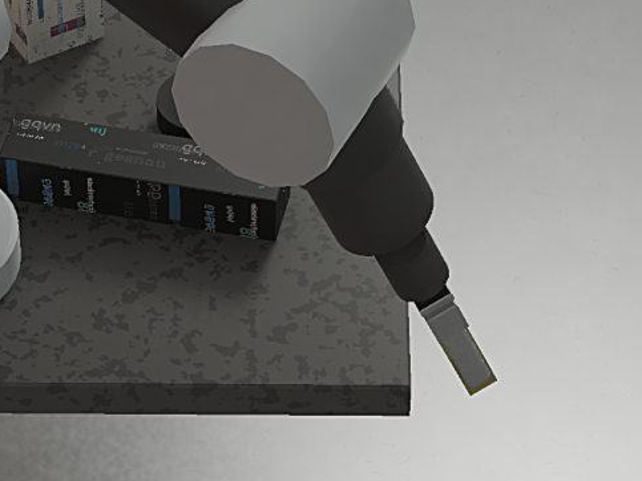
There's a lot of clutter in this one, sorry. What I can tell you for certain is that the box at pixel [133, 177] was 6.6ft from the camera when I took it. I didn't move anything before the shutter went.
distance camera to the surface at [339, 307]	6.5ft
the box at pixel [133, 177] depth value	6.6ft
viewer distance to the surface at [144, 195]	6.6ft
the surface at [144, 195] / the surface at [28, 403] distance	0.6ft
